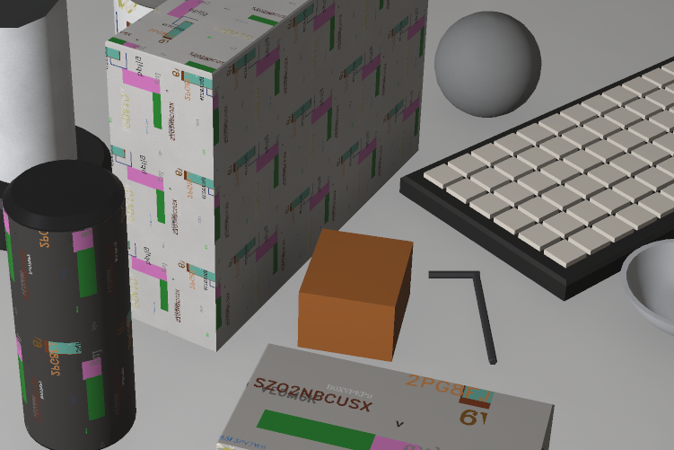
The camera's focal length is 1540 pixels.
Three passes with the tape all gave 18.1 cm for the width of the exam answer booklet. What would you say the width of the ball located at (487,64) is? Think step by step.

Distance from the camera ~ 95.3 cm
Edges: (450, 26), (525, 101)
Apparent size = sqrt((525 - 450)**2 + (101 - 26)**2) = 106 px
Physical size = distance from the camera * apparent size / focal length = 95.3 * 106 / 1540 = 6.6 cm
